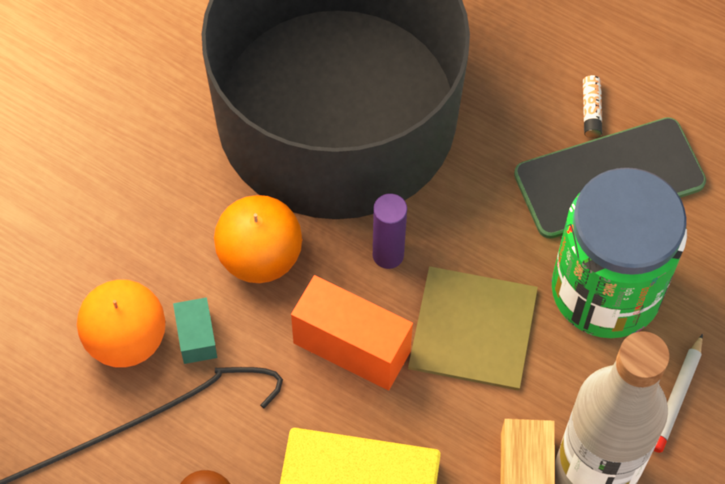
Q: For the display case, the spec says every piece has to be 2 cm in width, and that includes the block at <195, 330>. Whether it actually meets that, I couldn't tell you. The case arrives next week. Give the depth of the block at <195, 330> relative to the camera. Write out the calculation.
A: True span: about 2.5 cm
Edges: (178, 333), (211, 327)
Span in pixels = sqrt((211 - 178)^2 + (333 - 327)^2) = 34 px
Focal length: about 1700 px
Depth = focal length * true span / span in pixels = 1700 * 2.5 / 34 = 125.0 cm
